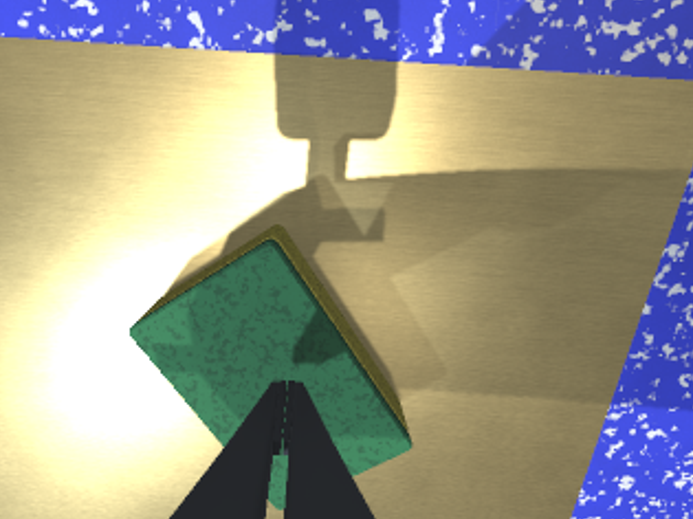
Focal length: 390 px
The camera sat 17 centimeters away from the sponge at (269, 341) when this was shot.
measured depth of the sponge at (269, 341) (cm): 17
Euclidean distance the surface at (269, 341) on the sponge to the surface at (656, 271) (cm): 19
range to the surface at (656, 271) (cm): 21
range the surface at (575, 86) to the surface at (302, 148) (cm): 12
